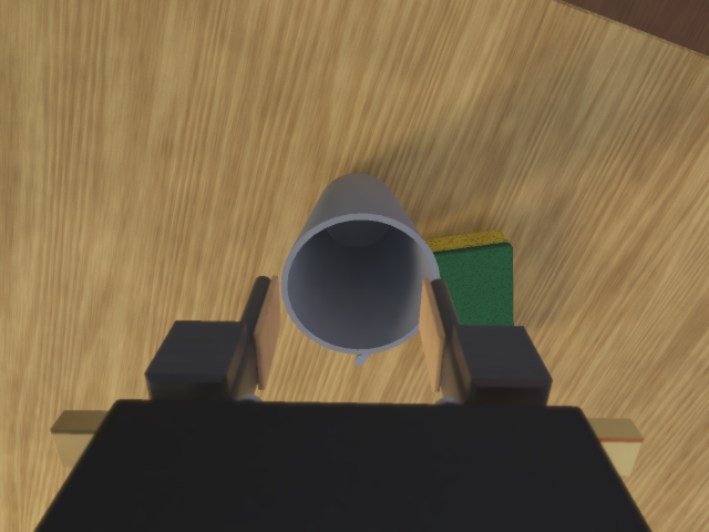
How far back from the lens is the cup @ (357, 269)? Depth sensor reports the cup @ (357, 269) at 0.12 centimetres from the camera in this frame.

Roughly 32 centimetres. The 0.12 centimetres figure must have the wrong number or unit.

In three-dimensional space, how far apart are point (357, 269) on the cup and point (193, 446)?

Approx. 24 centimetres

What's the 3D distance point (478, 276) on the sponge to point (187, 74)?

Approx. 21 centimetres

